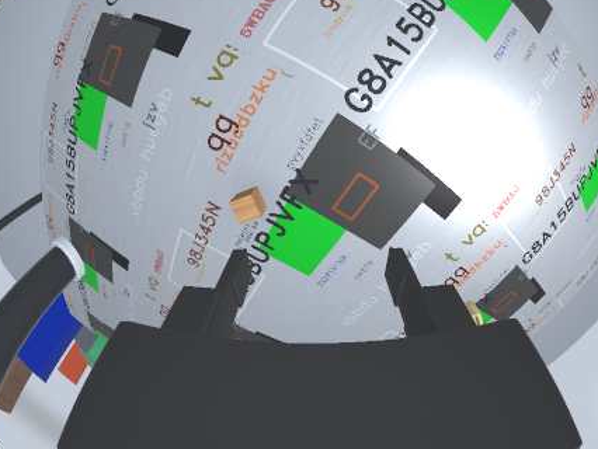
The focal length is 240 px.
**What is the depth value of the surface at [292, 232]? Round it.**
9 inches

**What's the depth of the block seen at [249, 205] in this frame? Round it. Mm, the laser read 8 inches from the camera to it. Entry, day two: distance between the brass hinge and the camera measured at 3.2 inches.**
8 inches

